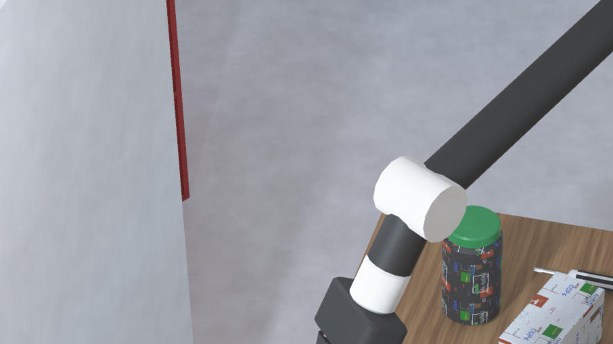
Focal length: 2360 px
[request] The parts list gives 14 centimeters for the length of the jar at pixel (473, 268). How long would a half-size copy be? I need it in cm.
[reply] 7 centimeters
